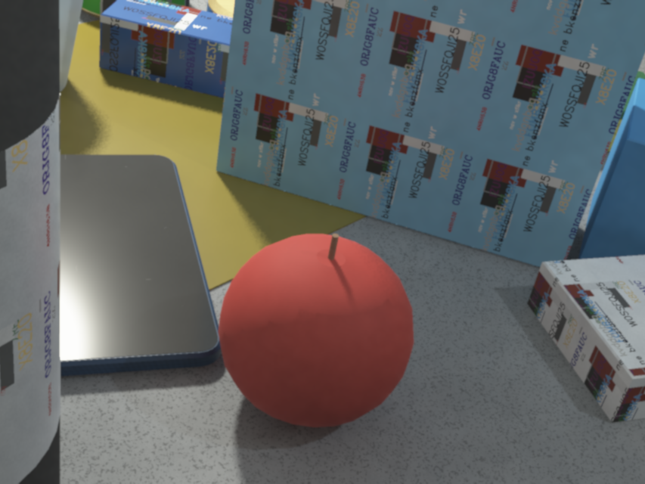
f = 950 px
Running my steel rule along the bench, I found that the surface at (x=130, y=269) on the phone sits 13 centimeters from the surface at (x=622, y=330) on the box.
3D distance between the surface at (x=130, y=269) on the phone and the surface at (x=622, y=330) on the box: 13 centimeters.
